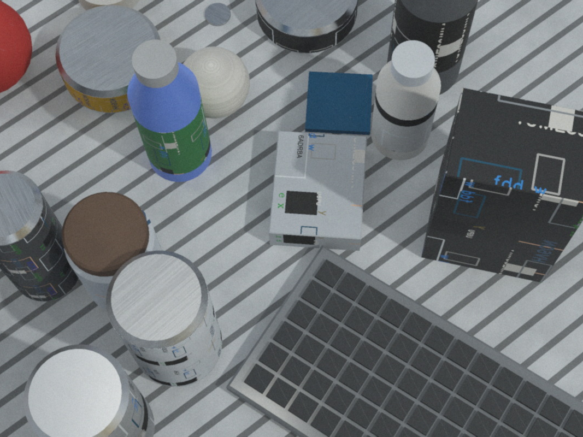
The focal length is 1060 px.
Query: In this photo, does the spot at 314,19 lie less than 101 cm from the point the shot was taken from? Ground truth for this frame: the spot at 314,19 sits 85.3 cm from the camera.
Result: Yes.
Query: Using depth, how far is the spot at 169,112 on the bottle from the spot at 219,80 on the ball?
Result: 8.7 cm.
